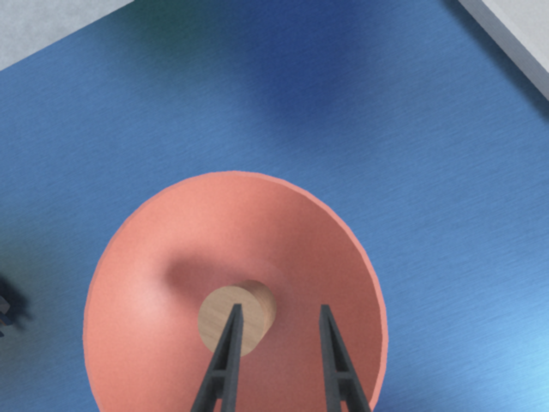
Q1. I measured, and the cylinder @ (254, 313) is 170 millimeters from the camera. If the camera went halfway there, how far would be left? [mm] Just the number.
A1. 85

